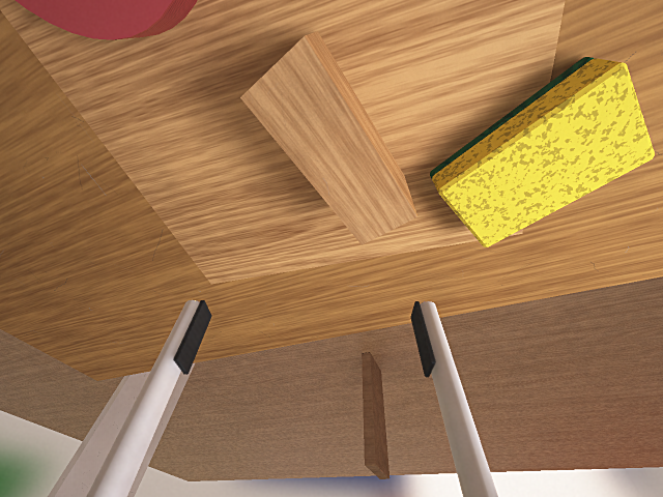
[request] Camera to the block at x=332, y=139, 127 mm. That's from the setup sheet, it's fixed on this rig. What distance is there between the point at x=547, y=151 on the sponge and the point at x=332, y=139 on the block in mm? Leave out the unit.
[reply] 115
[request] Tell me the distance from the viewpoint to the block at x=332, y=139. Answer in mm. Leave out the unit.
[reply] 127
